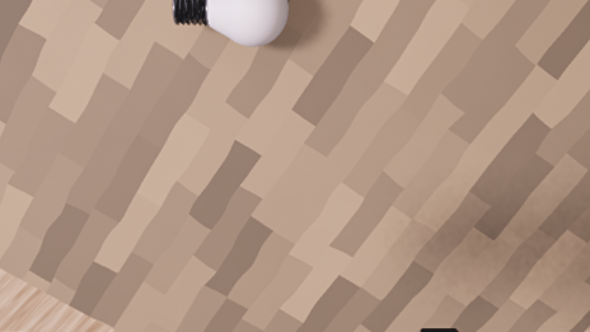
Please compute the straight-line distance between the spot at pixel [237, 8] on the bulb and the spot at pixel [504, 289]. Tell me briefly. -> About 19 centimetres apart.
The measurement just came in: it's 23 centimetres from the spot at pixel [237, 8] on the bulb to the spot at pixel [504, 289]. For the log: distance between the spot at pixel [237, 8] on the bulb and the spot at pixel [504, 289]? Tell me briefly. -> 23 centimetres
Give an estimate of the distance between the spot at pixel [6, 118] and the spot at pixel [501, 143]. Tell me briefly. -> I get 28 centimetres.
